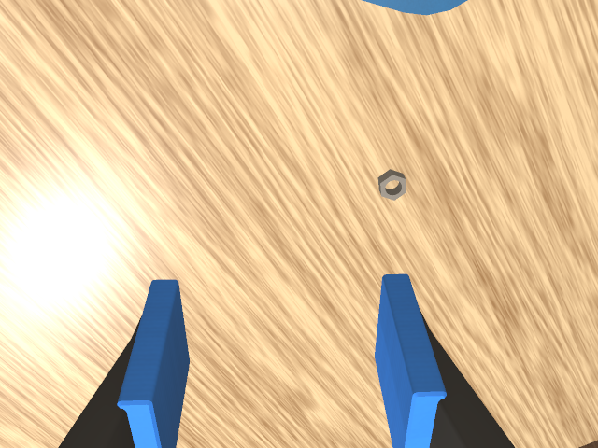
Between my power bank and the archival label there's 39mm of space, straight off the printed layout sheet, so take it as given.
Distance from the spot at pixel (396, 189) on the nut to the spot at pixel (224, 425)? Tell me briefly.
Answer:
Around 199mm, point to point.
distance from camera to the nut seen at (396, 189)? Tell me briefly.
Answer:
Depth: 297mm.
